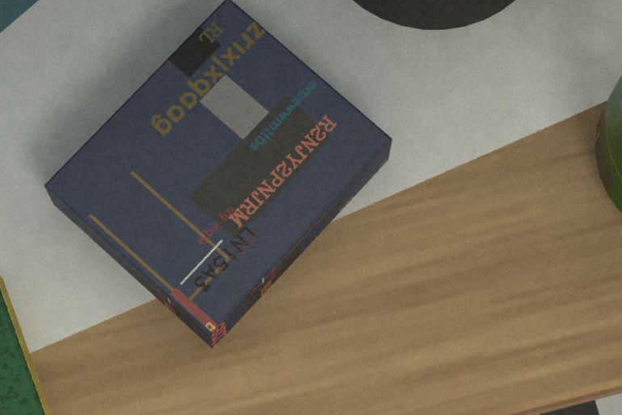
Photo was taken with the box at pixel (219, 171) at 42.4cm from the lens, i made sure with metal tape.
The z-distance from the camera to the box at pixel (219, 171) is 42.4cm.
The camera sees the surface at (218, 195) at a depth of 42.3cm.
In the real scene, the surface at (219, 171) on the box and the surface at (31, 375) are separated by 6.5cm, point to point.
